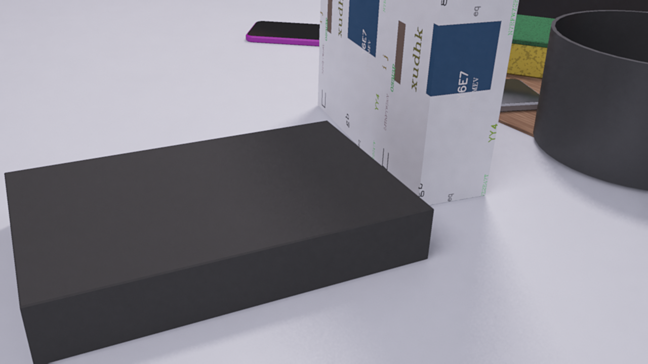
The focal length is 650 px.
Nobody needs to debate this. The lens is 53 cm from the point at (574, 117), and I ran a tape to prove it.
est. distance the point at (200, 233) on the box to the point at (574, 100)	33 cm
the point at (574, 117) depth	53 cm
